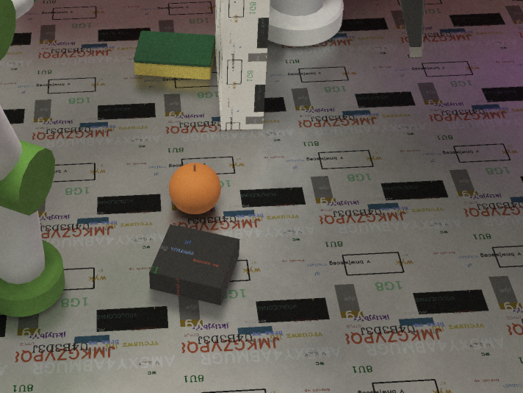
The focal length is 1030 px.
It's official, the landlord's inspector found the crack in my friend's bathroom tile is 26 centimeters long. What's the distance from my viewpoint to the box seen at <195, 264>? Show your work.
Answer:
Actual size ≈ 8.5 cm
Opposite edges: (156, 254), (232, 272)
Size in the image = sqrt((232 - 156)^2 + (272 - 254)^2) = 78 px
Distance = focal length * actual size / size in the image = 1030 * 8.5 / 78 = 112.2 cm
